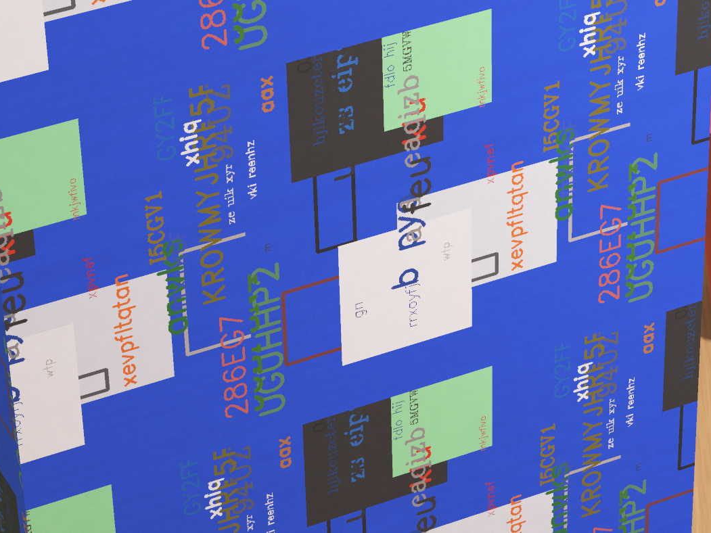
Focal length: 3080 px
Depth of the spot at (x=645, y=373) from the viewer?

around 815 mm

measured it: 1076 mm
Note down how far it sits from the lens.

1076 mm

